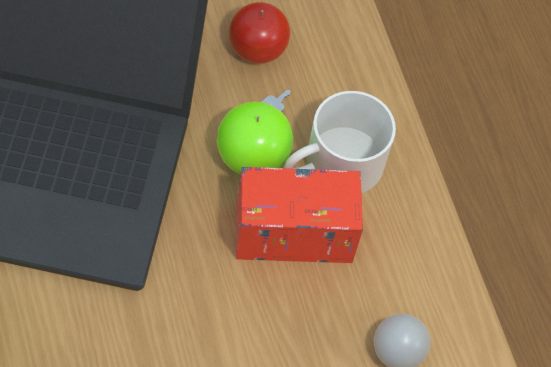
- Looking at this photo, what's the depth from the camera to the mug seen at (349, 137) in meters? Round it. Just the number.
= 1.5
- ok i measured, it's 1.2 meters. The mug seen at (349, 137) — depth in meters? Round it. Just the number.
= 1.2
